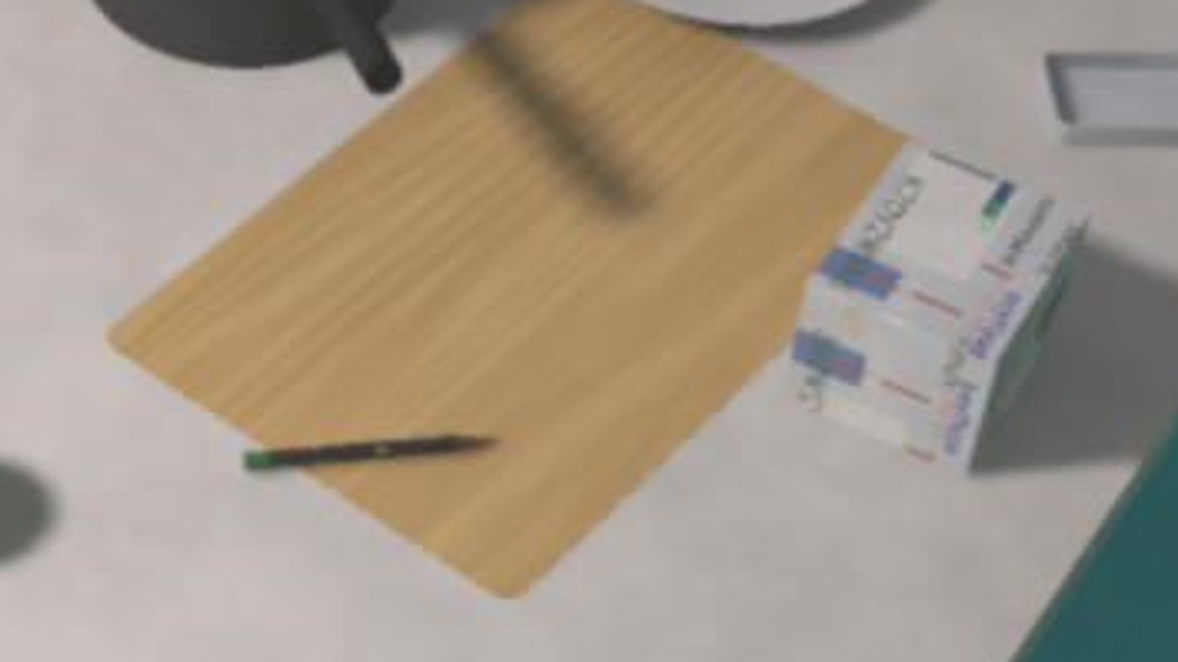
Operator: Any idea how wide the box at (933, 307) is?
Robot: Around 0.13 metres, I'd say.
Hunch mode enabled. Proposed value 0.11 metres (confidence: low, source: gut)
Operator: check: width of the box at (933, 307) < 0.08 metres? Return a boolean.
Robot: False
